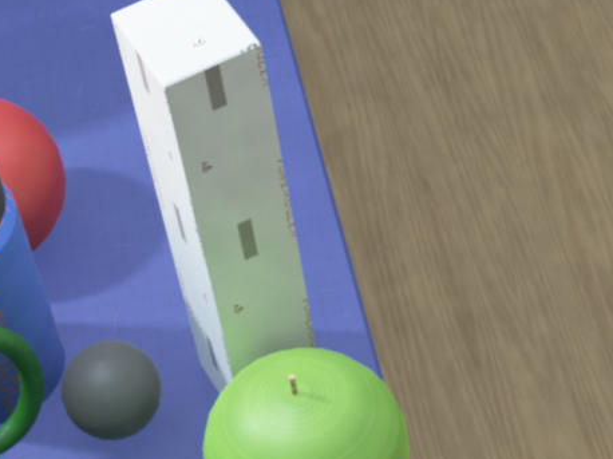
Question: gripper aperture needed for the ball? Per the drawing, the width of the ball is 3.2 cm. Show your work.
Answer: Real size = 3.2 cm (given)
Answer: 3.2 cm
